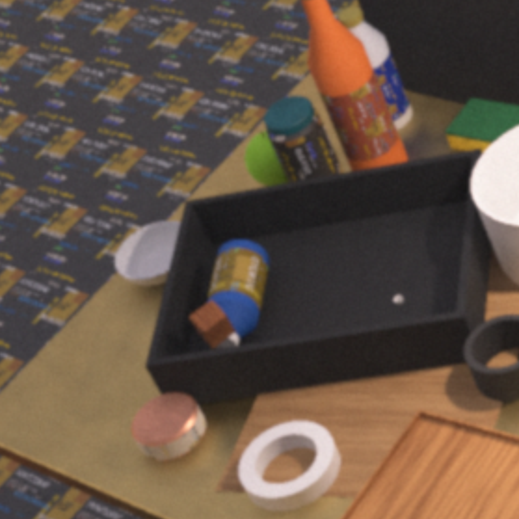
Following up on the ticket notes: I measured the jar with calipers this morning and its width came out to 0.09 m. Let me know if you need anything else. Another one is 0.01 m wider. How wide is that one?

0.1 m

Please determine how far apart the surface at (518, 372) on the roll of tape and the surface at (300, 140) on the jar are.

0.67 m

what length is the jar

0.15 m

